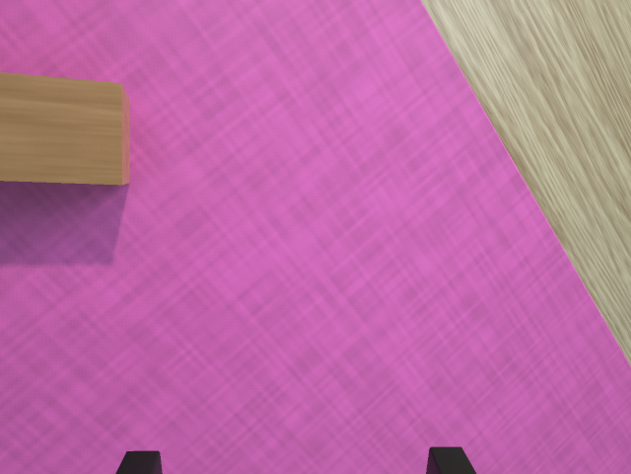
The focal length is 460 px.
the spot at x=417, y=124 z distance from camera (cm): 22
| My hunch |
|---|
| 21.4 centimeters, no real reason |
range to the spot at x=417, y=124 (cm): 22
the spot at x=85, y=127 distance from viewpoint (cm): 14.4
